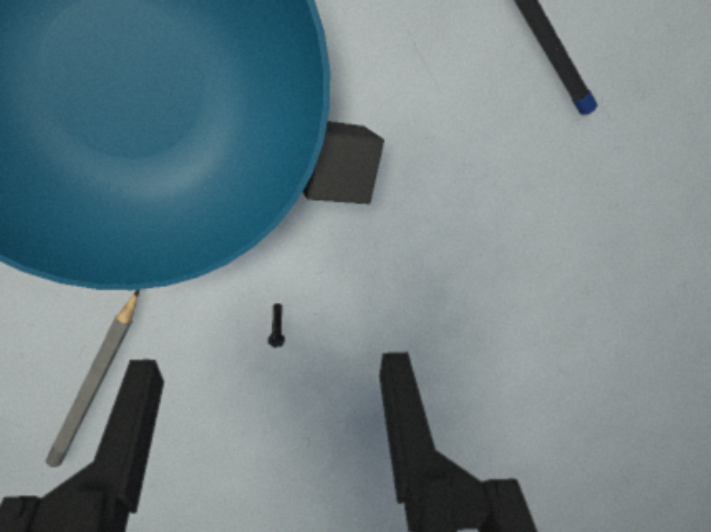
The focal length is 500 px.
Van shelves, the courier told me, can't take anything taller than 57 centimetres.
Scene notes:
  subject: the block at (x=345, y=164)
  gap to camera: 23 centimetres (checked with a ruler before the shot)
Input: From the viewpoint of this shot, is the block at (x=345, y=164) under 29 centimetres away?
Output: yep
